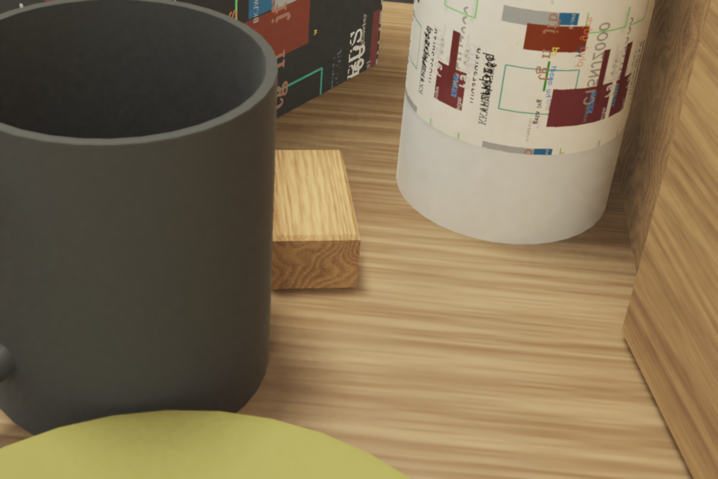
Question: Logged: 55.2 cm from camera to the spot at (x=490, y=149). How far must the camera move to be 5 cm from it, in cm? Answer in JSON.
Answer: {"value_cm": 50.2}

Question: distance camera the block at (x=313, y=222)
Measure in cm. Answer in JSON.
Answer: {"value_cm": 52.7}

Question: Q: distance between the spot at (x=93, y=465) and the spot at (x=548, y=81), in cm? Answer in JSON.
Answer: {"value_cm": 27.7}

